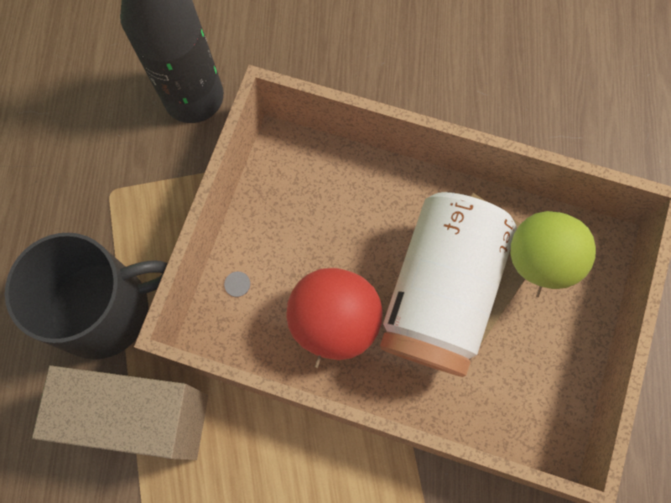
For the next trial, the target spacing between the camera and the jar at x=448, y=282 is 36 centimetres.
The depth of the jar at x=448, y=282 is 57.8 centimetres.
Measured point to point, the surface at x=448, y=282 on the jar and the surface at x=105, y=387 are 27.1 centimetres apart.
